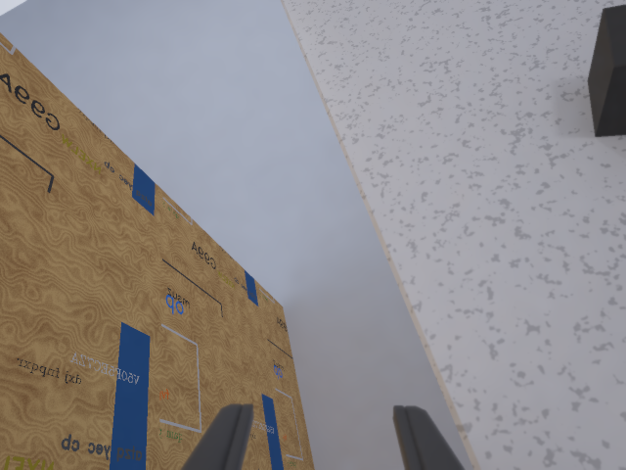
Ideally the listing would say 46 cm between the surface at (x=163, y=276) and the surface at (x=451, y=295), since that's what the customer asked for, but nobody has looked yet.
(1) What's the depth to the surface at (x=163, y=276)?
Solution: 54.2 cm
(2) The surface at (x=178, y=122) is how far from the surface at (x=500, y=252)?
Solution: 166.9 cm
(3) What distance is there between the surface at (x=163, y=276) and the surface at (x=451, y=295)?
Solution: 46.7 cm
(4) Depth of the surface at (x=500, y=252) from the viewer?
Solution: 15 cm
